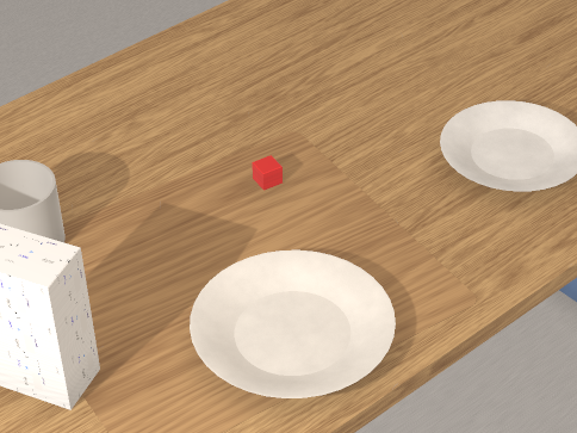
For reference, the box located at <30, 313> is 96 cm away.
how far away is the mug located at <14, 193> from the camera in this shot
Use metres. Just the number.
1.17
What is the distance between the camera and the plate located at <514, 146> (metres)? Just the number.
1.25
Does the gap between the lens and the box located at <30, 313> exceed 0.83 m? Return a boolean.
True
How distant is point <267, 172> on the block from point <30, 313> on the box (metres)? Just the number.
0.31
